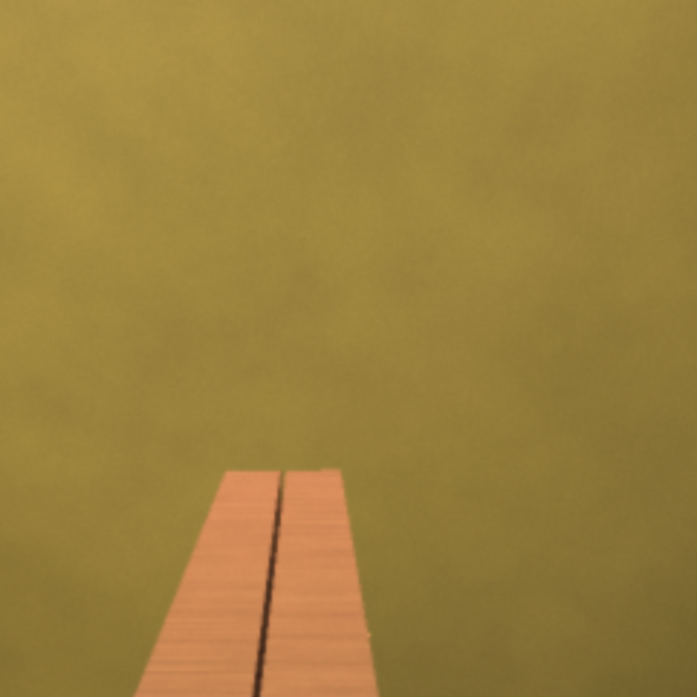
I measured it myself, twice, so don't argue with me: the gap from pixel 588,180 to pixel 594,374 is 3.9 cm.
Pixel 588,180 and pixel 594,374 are 3.9 cm apart.
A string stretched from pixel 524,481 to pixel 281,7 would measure 10.4 cm.
